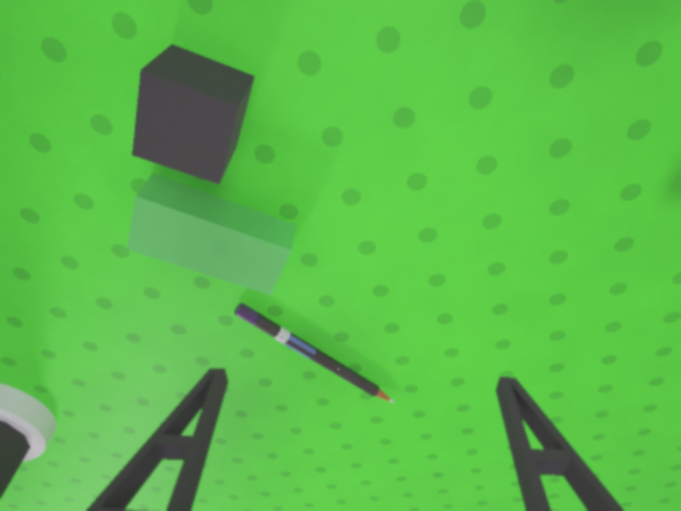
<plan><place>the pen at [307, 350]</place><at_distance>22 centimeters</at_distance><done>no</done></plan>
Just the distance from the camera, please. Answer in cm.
29.2 centimetres
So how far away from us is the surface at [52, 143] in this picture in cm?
21.4 centimetres
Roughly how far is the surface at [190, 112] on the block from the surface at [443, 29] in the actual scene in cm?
10.4 centimetres
